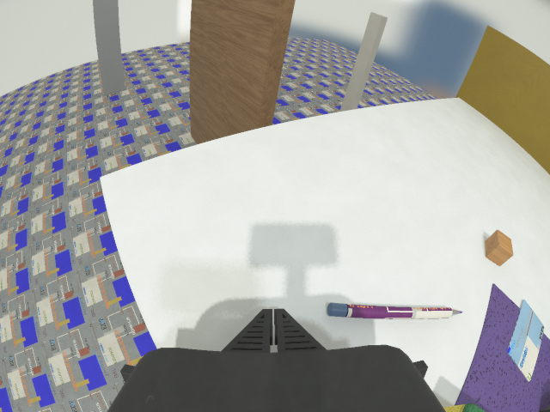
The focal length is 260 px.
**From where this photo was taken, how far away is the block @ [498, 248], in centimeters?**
around 20.8 cm

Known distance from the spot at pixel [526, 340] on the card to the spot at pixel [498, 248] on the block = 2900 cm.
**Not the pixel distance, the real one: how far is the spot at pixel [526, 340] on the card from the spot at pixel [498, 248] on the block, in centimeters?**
About 11 cm, going by the photo. Is 2900 cm a typo?

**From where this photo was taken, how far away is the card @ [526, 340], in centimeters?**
around 15.3 cm

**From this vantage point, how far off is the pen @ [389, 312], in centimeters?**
around 16.3 cm

